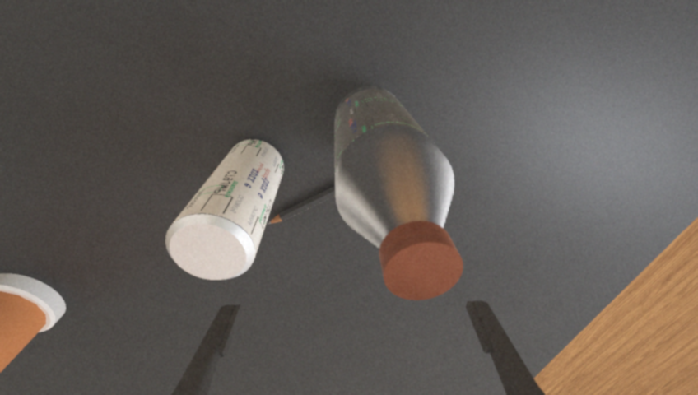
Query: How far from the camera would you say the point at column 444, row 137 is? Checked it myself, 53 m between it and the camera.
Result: 53 m can't be right. It looks like about 0.288 m.
